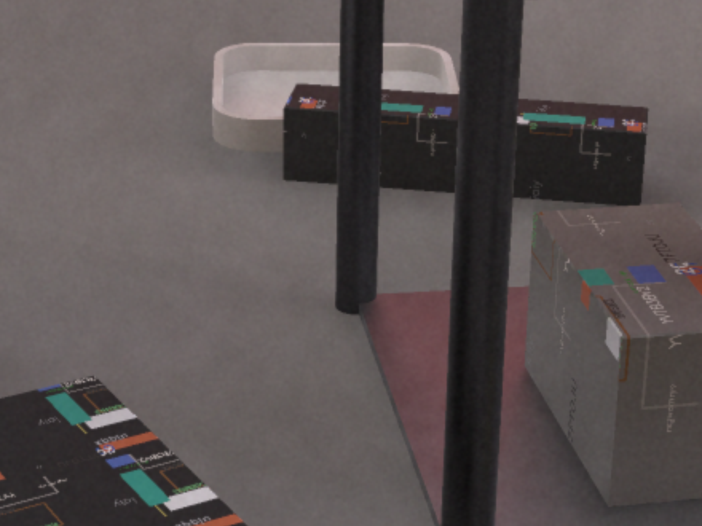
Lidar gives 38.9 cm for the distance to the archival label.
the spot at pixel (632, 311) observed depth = 82.8 cm.
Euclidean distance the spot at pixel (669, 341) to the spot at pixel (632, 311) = 2.3 cm.
